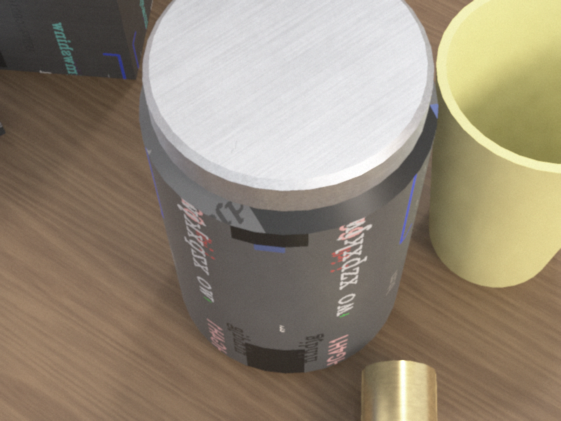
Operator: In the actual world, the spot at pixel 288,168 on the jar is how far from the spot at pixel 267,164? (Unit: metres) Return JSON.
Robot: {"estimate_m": 0.005}
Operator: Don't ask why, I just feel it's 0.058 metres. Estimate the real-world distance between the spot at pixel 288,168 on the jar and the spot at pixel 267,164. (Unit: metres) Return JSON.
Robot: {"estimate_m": 0.005}
